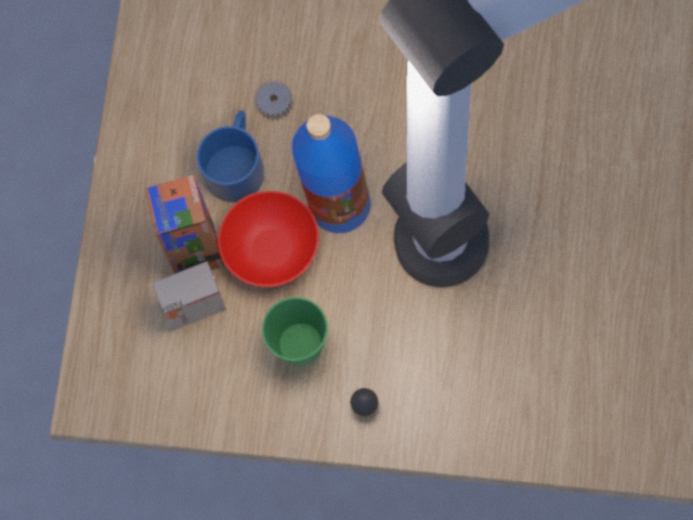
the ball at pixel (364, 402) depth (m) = 3.68
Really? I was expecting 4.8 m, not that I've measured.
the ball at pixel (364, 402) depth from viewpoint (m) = 3.68
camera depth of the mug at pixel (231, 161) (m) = 3.84
